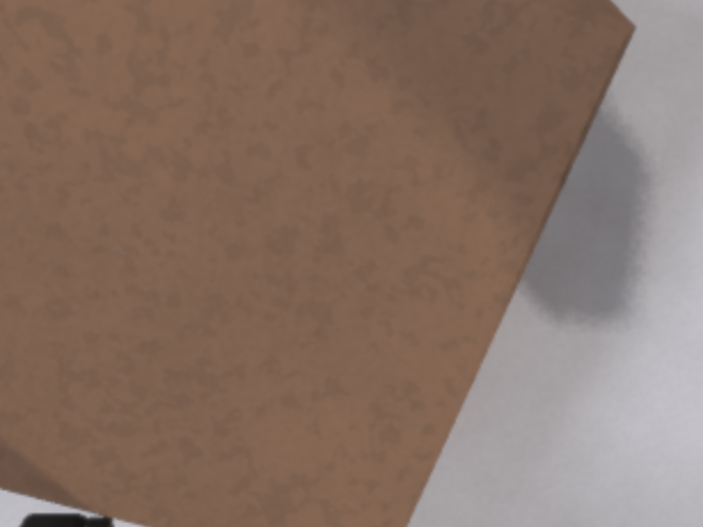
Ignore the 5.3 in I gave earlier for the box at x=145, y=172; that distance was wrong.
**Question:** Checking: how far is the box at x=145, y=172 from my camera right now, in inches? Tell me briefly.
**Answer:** Roughly 4 in.

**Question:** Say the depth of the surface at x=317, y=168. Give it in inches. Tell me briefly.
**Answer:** It's 4 in away.

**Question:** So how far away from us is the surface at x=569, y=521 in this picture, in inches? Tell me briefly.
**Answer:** I'd estimate 5.7 in.

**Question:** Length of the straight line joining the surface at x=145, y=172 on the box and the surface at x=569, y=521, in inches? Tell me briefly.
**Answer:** I get 2.9 in.

